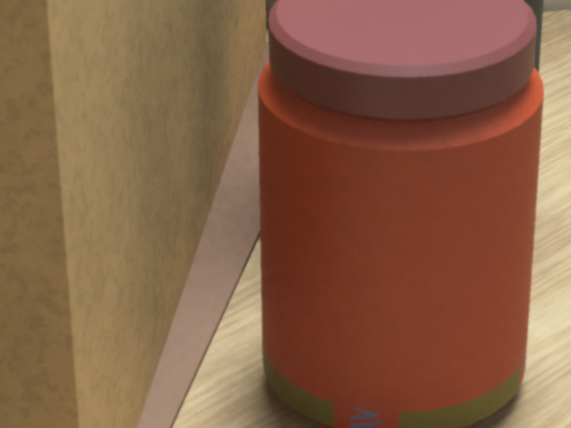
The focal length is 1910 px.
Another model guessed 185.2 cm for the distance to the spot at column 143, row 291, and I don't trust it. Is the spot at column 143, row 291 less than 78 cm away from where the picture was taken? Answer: Yep
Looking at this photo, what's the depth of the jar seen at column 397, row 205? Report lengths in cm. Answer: 46.2 cm
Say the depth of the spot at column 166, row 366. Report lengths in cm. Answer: 53.2 cm
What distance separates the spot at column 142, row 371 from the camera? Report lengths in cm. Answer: 51 cm
